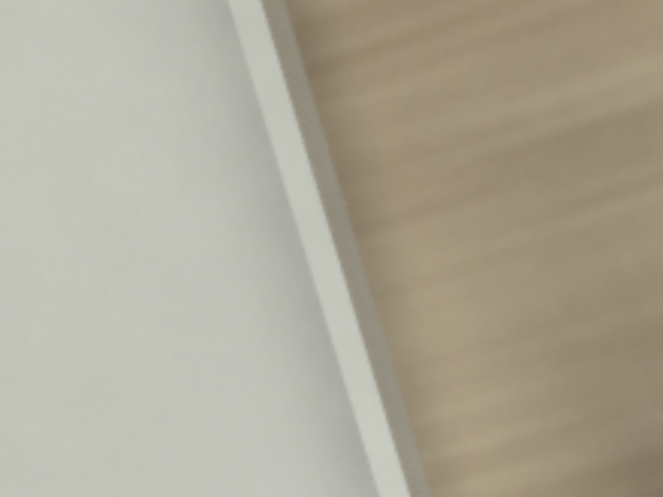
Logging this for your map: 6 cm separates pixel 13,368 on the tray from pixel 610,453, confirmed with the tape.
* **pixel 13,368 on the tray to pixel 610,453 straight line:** 6 cm
